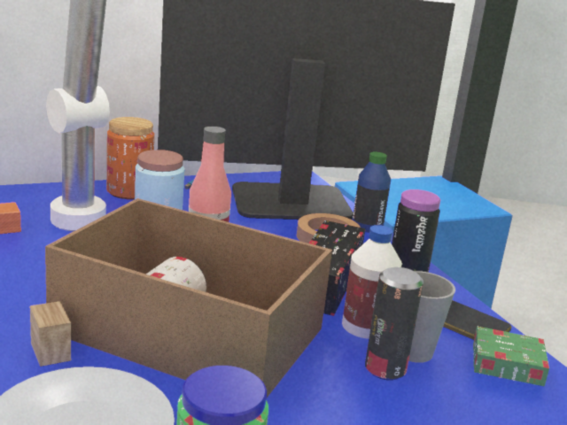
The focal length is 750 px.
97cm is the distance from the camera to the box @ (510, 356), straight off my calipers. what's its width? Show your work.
Depth ~ 97.0 cm (from the question)
Opposite edges: (473, 348), (547, 363)
Span in pixels = sqrt((547 - 473)**2 + (363 - 348)**2) = 76 px
Physical span = depth * span in pixels / focal length = 97.0 * 76 / 750 = 9.8 cm
